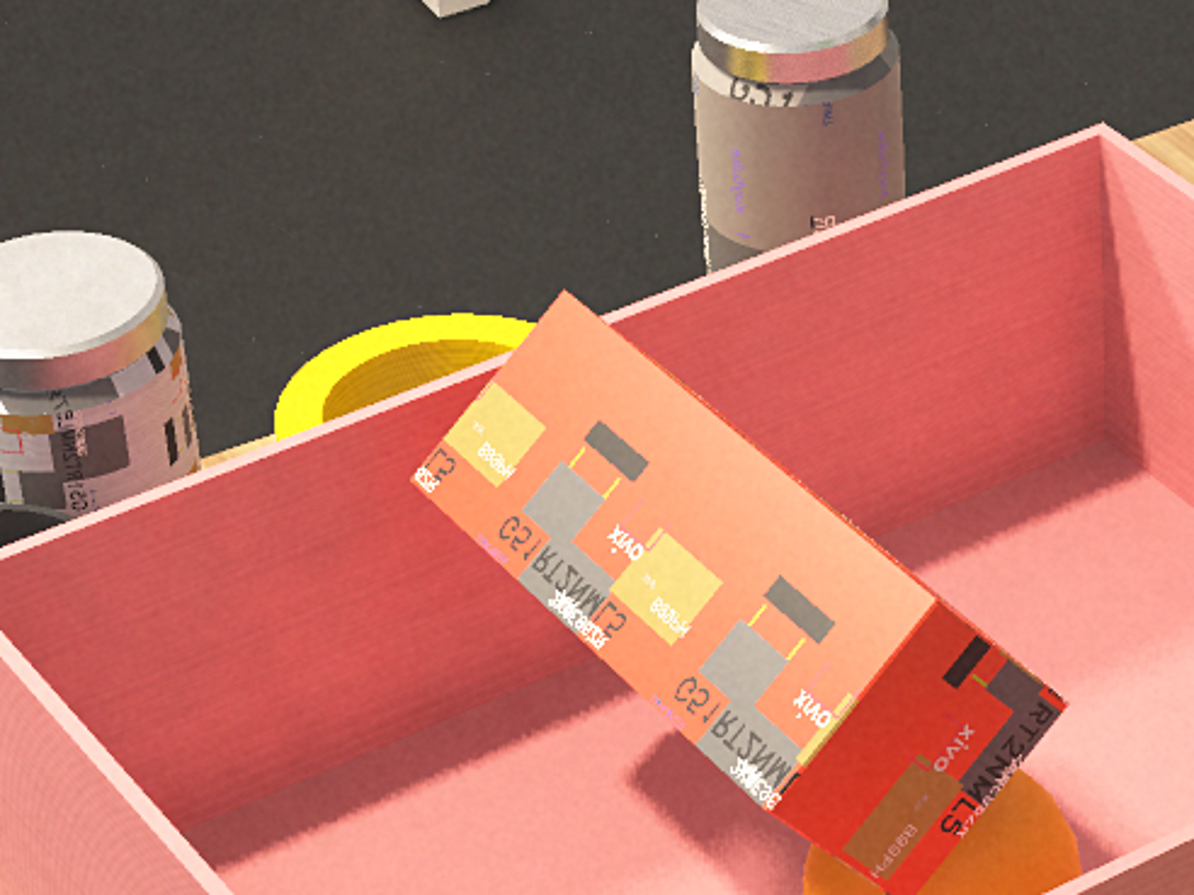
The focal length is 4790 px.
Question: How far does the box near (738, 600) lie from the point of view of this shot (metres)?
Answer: 1.27 m

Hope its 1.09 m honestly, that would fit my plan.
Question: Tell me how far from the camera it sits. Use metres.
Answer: 1.27 m

